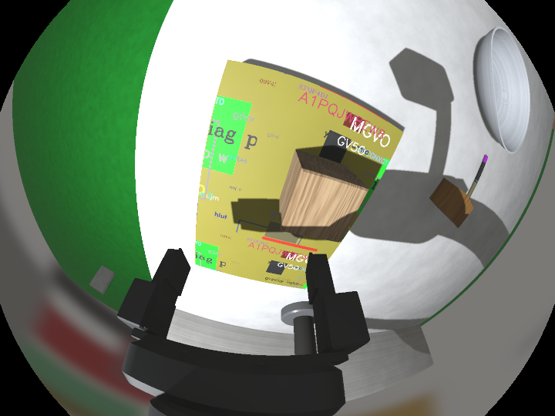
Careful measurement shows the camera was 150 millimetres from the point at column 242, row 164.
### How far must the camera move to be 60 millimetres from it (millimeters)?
90

